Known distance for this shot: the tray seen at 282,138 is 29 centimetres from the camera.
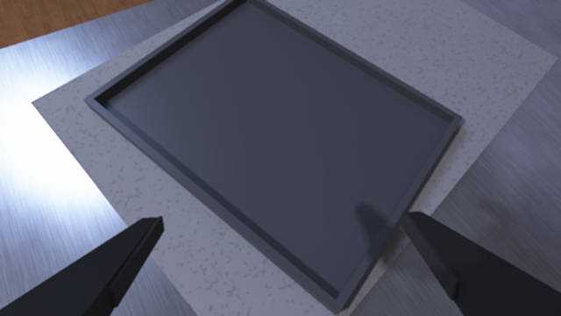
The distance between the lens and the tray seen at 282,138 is 29 centimetres.
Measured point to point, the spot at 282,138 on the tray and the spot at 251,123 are 3 centimetres apart.
